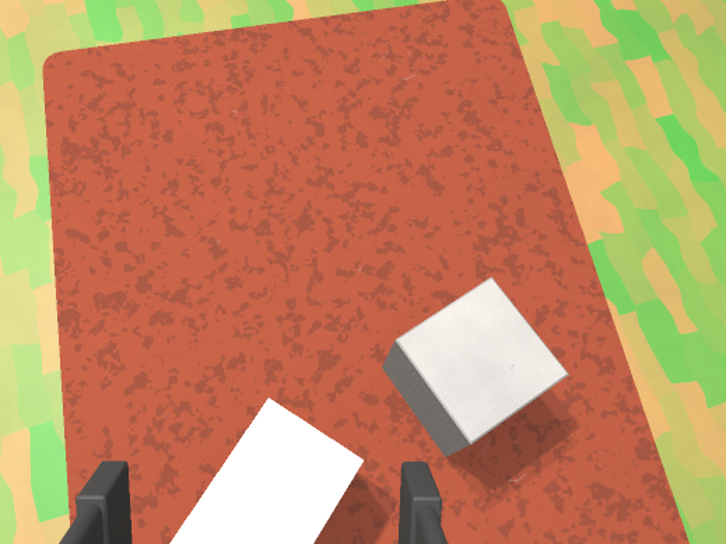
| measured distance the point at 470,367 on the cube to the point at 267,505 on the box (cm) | 9.3 |
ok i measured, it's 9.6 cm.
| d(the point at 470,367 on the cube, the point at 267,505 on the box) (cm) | 9.6 |
